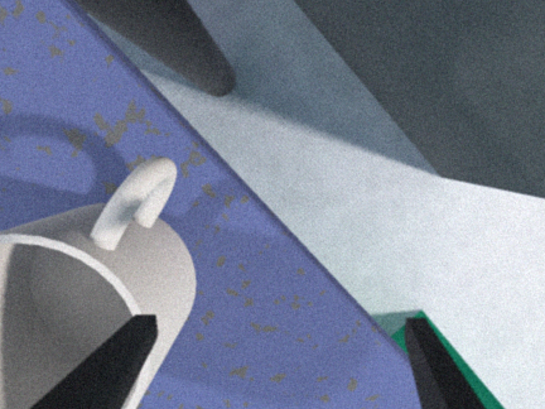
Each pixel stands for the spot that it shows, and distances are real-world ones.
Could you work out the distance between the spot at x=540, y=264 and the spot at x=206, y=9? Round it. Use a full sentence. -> The 3D distance between the spot at x=540, y=264 and the spot at x=206, y=9 comes to 110 cm.
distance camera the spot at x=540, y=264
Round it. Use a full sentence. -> The camera sees the spot at x=540, y=264 at a depth of 111 cm.
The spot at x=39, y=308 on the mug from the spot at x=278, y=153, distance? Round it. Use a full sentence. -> A straight line from the spot at x=39, y=308 on the mug to the spot at x=278, y=153 would be 89 cm long.
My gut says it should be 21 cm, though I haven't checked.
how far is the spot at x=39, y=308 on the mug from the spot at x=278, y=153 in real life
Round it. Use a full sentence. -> From the spot at x=39, y=308 on the mug to the spot at x=278, y=153 it is 89 cm.
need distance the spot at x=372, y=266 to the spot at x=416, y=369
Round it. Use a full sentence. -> Between the spot at x=372, y=266 and the spot at x=416, y=369, the distance is 107 cm.
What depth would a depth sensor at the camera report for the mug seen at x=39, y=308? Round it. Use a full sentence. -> Along the camera's viewing axis, the mug seen at x=39, y=308 is 24 cm out.
